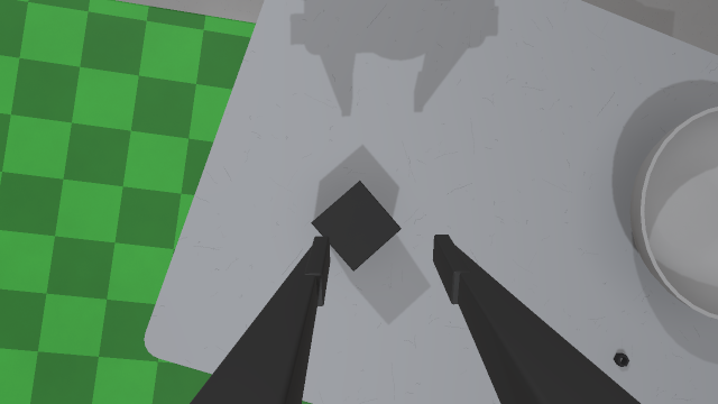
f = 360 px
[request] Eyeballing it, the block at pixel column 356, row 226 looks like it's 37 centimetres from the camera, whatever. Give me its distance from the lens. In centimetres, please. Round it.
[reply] 25 centimetres
